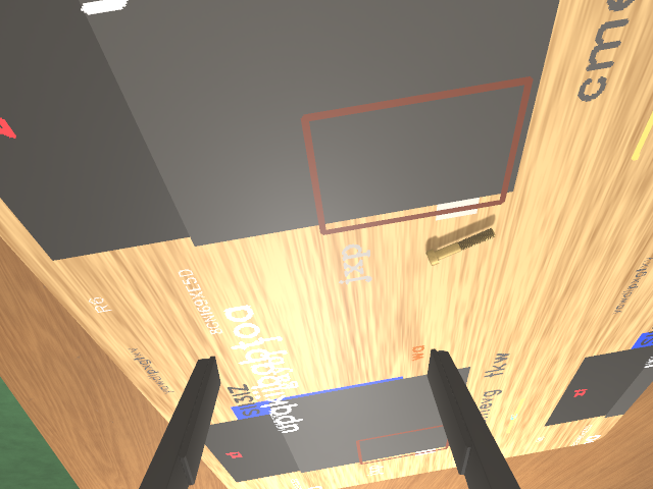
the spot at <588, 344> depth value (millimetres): 273
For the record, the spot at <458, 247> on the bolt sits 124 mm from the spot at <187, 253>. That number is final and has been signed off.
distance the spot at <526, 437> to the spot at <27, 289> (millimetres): 417
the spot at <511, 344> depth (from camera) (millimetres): 260
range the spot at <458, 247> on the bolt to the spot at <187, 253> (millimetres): 124
